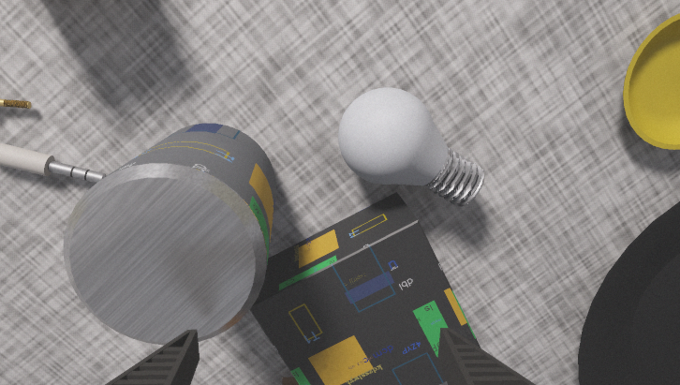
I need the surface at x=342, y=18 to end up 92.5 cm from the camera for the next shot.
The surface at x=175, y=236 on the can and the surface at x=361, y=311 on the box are 11.8 cm apart.
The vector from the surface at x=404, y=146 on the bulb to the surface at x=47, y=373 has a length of 27.3 cm.
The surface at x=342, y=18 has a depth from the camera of 25.3 cm.
